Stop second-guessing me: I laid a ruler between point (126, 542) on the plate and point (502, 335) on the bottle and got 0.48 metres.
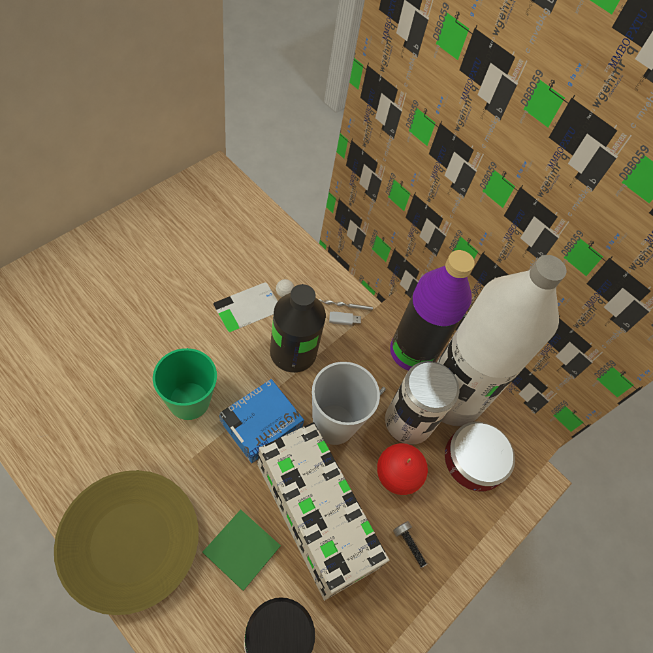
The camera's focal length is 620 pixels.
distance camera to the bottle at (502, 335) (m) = 0.636
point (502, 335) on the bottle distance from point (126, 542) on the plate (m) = 0.48
